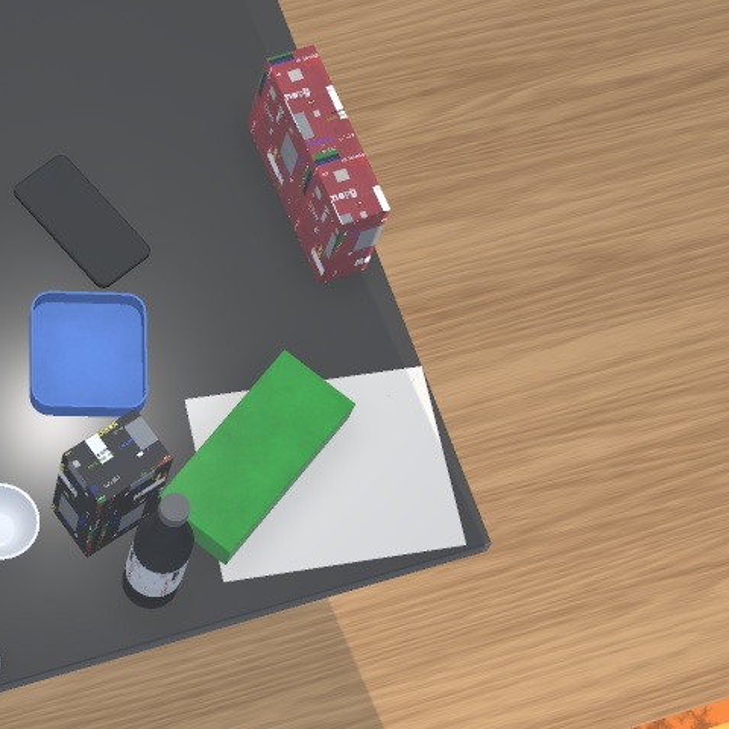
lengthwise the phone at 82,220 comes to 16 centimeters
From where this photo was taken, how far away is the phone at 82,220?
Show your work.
Physical size: about 16.0 cm (your figure)
Opposite edges: (35, 170), (127, 271)
Size in the image = sqrt((127 - 35)^2 + (271 - 170)^2) = 137 px
Focal length: about 2640 px
Depth = focal length * physical size / size in the image = 2640 * 16.0 / 137 = 308.3 cm
